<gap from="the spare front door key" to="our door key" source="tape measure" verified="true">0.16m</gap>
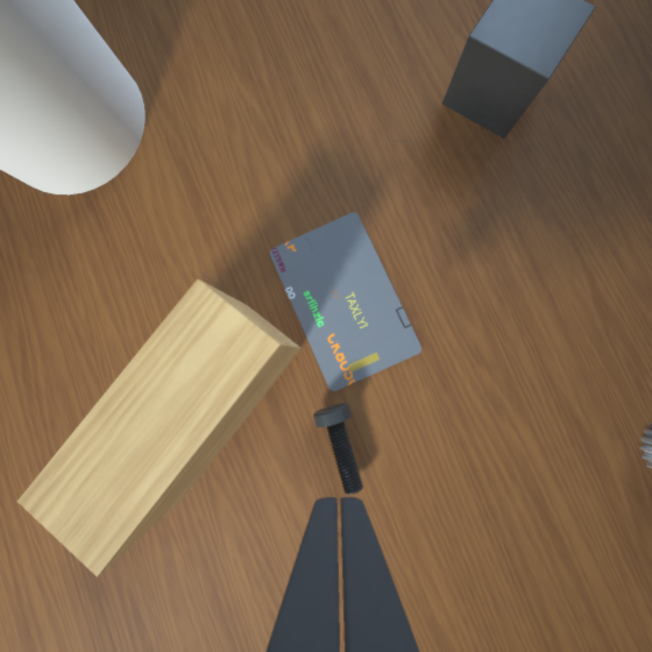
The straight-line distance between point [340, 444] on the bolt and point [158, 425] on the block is 0.08m.
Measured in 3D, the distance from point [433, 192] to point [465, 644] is 0.23m.
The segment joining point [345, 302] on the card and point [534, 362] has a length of 0.1m.
